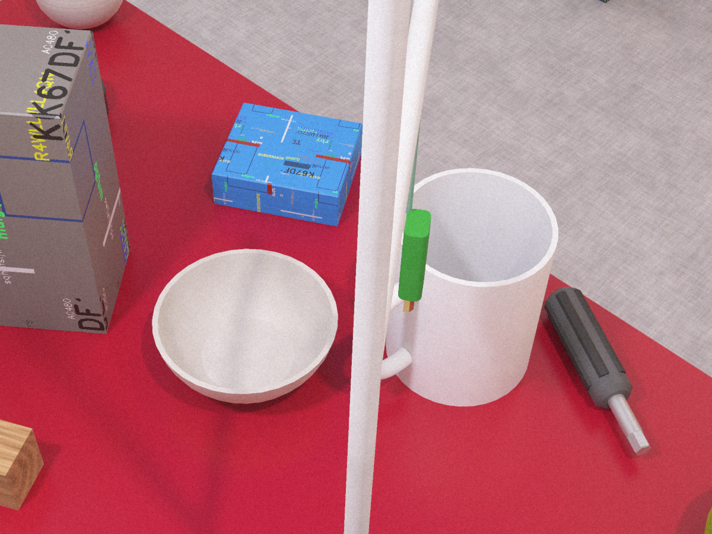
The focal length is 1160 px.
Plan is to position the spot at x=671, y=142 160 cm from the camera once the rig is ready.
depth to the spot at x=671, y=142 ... 171 cm
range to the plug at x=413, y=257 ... 48 cm
